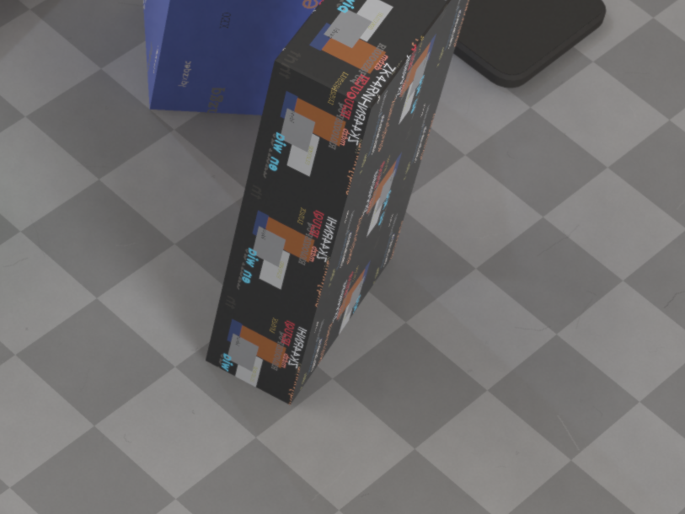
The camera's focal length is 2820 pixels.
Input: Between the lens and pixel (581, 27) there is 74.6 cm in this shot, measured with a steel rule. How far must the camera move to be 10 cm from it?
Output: 64.6 cm
